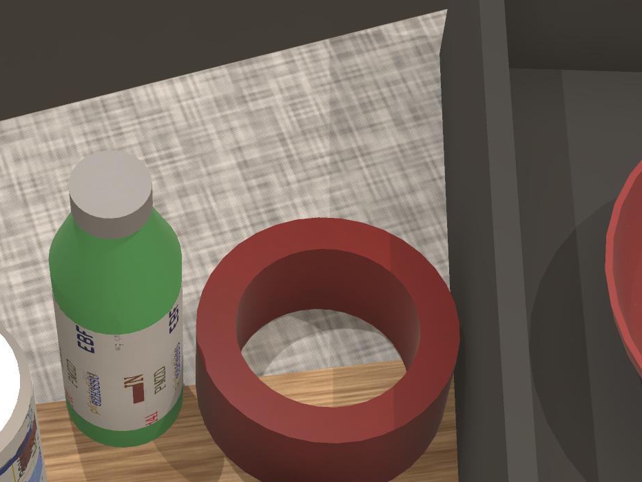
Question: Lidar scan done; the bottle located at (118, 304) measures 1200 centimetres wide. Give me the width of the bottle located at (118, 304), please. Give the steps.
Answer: 1200 centimetres can't be right, so I'll go by the picture.
Distance from the camera ≈ 68.9 cm
Edges: (53, 306), (182, 291)
Span in the image = sqrt((182 - 53)^2 + (306 - 291)^2) = 130 px
Focal length ≈ 1800 px
Actual span = distance from the camera * span in the image / focal length = 68.9 * 130 / 1800 = 5.0 cm
